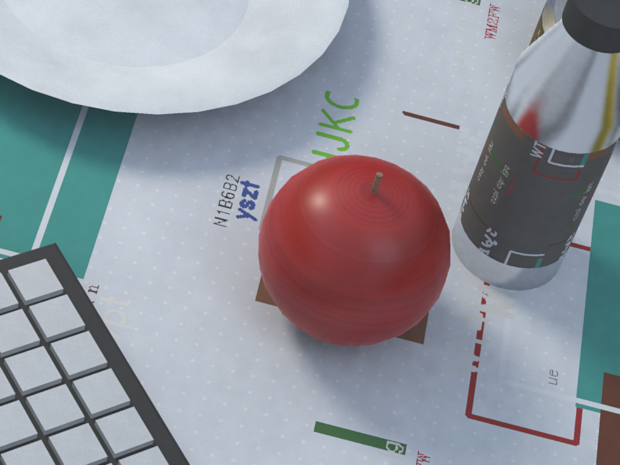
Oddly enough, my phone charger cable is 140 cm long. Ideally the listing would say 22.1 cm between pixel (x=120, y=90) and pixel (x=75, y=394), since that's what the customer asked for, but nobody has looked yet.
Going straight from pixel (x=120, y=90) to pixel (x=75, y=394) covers 16.1 cm.
